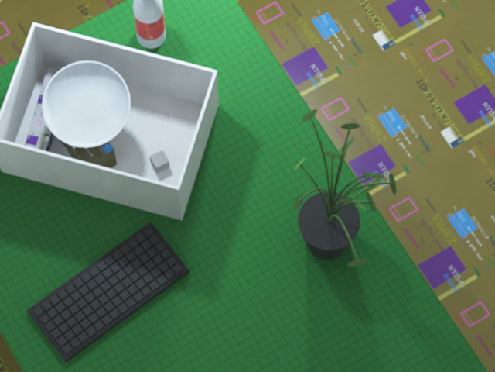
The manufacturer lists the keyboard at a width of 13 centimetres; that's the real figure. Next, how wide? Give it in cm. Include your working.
True size = 13.0 cm (from the question)
Answer: 13.0 cm
